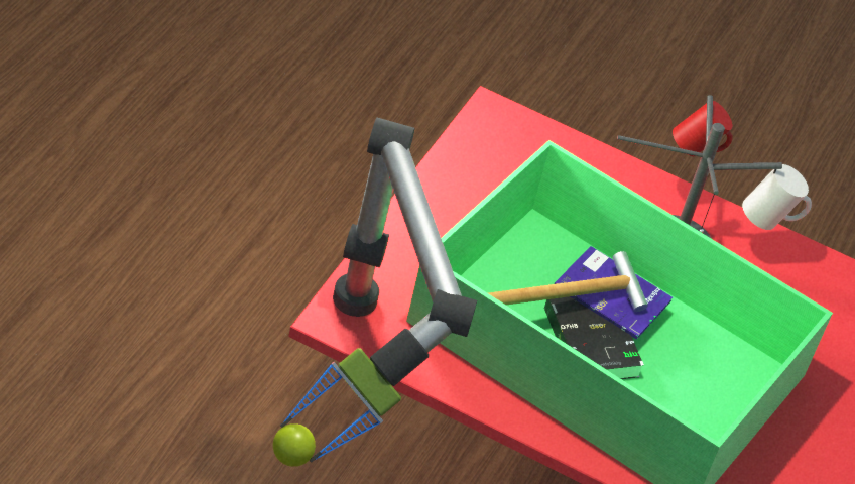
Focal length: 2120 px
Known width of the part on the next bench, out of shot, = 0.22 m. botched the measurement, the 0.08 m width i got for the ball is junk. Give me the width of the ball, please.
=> Close to 0.06 m.
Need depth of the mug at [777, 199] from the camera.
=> It's roughly 3.82 m from the lens.
